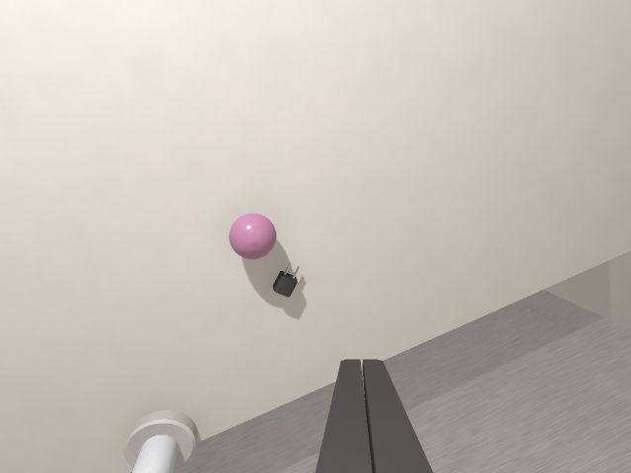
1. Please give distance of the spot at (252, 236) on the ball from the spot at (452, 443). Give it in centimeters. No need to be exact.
55 centimetres
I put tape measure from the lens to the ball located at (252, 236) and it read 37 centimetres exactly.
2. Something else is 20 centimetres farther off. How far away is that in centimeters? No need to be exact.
57 centimetres
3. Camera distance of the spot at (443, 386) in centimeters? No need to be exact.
71 centimetres
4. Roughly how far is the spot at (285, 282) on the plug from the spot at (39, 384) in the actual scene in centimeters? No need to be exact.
33 centimetres
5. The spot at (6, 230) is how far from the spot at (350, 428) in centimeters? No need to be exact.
46 centimetres
